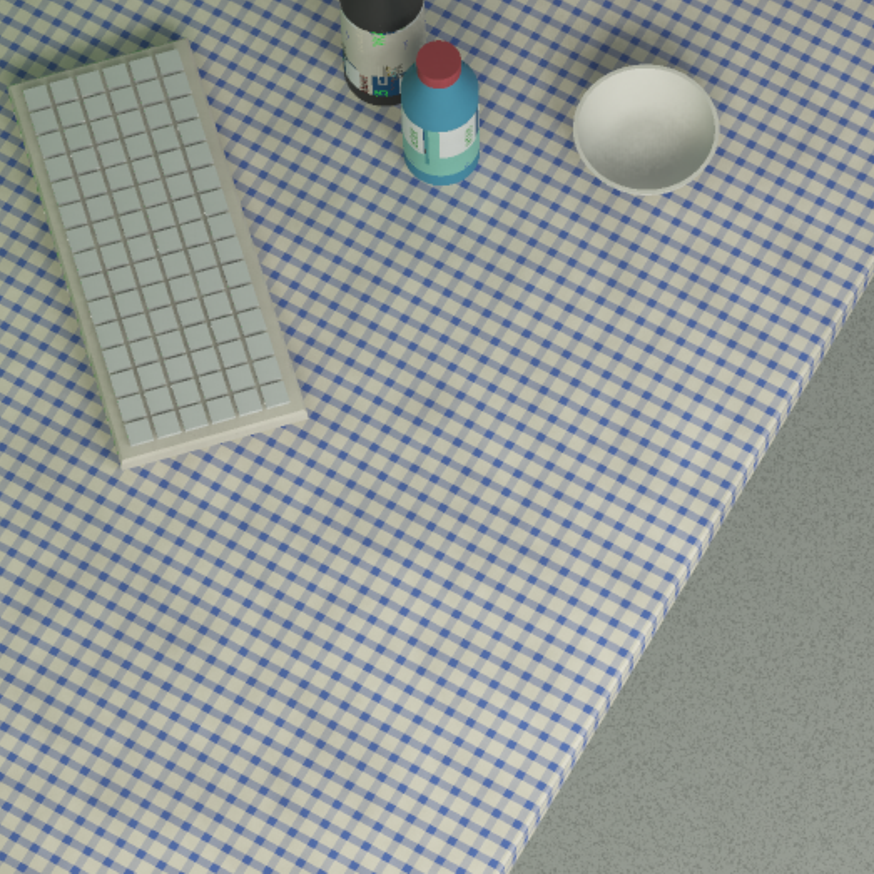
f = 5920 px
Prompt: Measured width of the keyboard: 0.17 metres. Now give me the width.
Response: 0.17 metres.

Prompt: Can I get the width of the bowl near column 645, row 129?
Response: 0.13 metres.

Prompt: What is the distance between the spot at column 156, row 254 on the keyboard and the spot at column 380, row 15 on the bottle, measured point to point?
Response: 0.3 metres.

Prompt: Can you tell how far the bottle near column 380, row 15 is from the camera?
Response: 5.26 metres.

